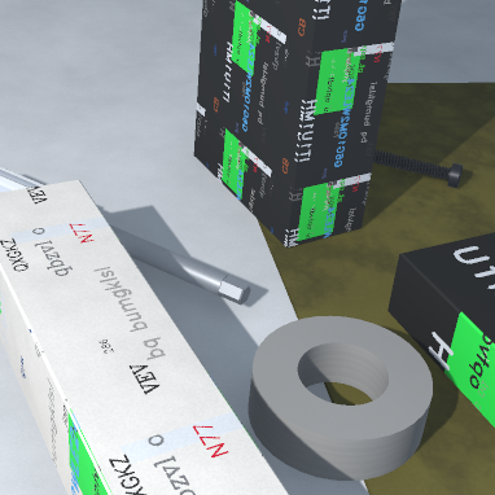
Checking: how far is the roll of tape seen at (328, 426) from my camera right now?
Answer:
29.9cm
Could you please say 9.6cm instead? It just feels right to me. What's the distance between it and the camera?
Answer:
29.9cm
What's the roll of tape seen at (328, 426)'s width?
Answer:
6cm
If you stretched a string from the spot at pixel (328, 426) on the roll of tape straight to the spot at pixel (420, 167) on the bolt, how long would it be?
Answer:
21.1cm
